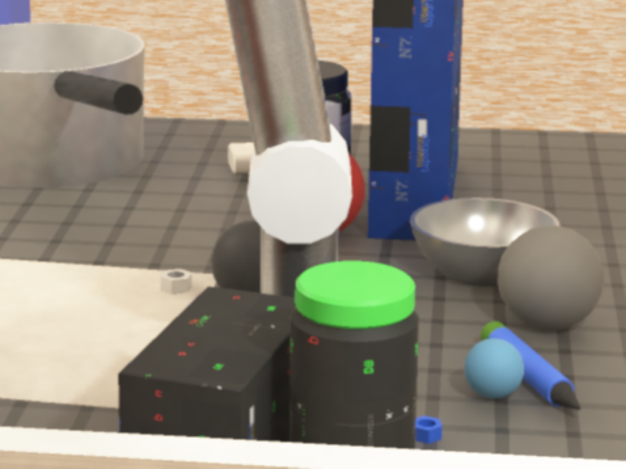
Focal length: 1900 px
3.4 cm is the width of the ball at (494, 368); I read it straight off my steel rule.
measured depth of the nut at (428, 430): 105.9 cm
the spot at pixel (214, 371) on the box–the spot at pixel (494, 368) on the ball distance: 20.7 cm
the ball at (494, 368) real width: 3.4 cm
